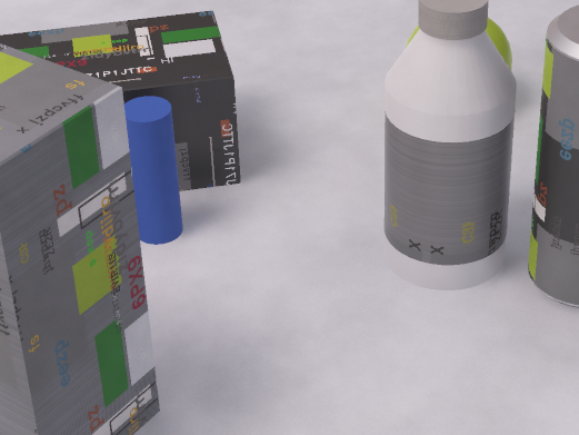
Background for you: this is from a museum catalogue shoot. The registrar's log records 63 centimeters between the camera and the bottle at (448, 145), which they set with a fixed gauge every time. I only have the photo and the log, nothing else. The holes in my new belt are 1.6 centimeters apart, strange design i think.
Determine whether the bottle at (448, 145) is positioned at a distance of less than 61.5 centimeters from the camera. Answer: no
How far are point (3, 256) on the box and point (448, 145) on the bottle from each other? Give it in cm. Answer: I get 22.6 centimeters.
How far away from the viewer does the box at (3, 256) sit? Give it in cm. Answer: The depth is 49.5 centimeters.
